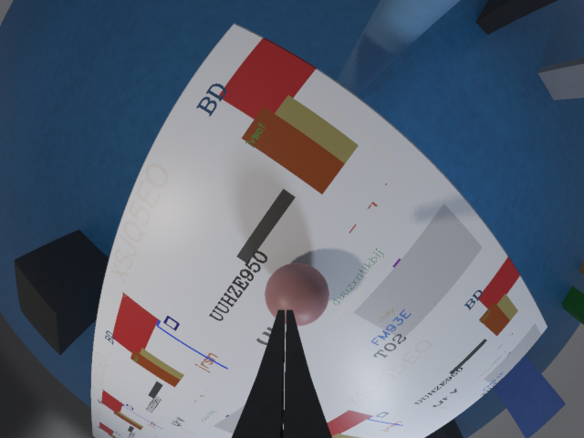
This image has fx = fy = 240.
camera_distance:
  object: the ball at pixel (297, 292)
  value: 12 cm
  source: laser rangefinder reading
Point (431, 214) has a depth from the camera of 14.3 cm.
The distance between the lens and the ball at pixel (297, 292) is 12 cm.
